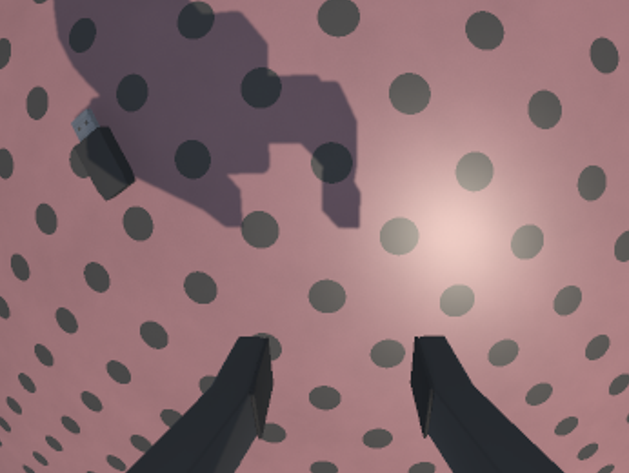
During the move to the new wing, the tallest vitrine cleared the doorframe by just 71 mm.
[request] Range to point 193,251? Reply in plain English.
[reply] Along the camera's viewing axis, point 193,251 is 190 mm out.
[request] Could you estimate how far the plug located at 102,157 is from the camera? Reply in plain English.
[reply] Measured from the camera, the plug located at 102,157 is 168 mm away.
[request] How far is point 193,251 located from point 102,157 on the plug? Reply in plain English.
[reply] Between point 102,157 on the plug and point 193,251, the distance is 63 mm.
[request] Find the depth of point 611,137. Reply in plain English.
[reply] Seen from the camera, point 611,137 lies at a depth of 153 mm.
